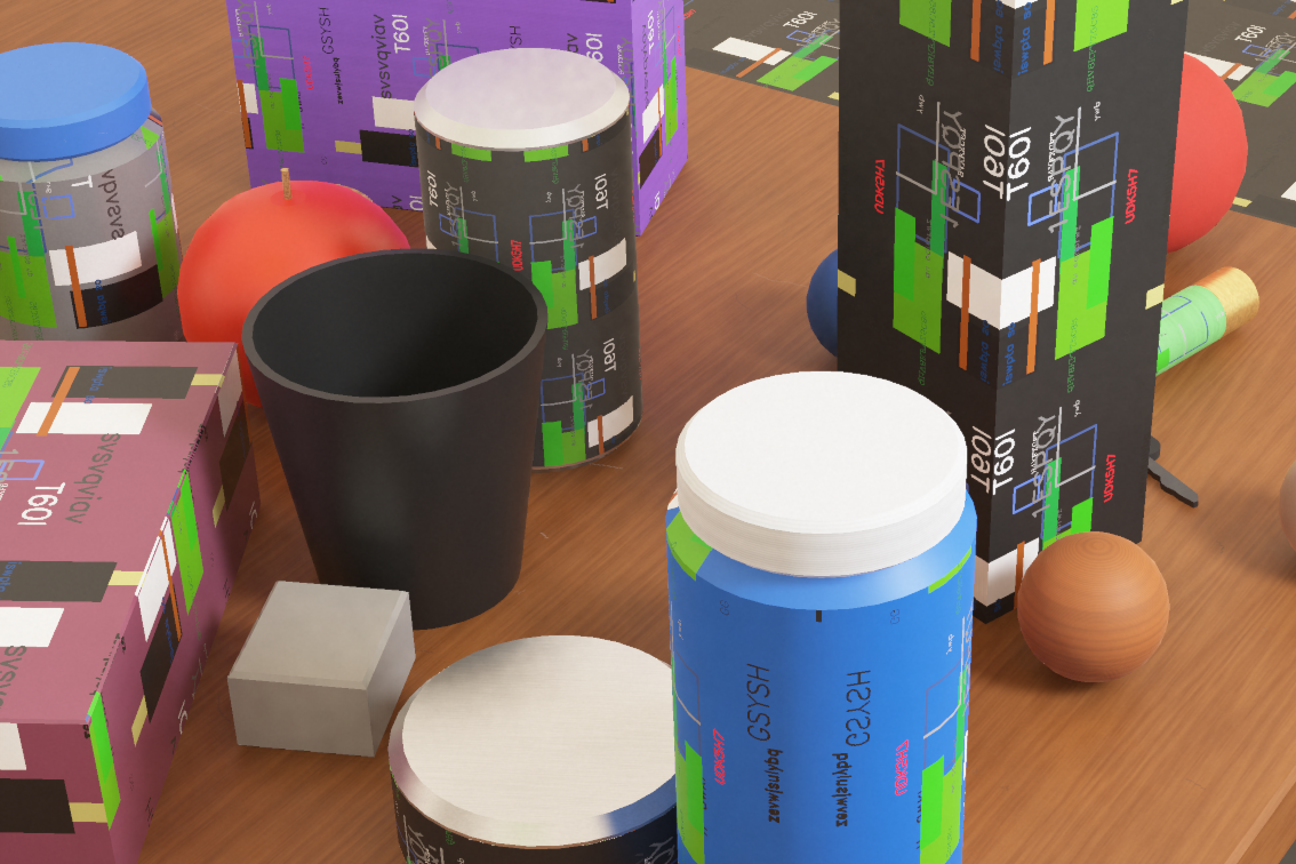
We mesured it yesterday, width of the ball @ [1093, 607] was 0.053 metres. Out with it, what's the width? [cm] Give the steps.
Real size ≈ 5.3 cm, as given
No estimate is needed, so the answer is 5.3 cm.
